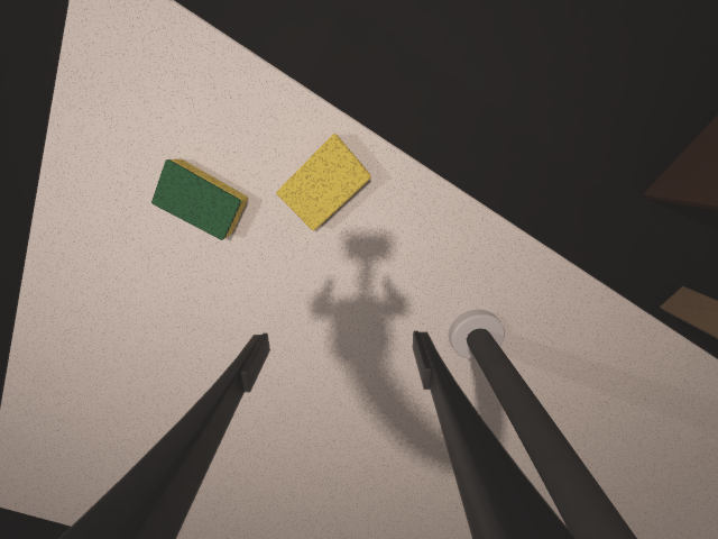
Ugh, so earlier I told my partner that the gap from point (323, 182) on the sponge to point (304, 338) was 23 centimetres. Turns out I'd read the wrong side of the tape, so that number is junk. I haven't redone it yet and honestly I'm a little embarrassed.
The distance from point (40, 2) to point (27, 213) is 78 centimetres.
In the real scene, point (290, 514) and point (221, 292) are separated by 60 centimetres, point to point.
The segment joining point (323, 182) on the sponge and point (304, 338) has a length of 27 centimetres.
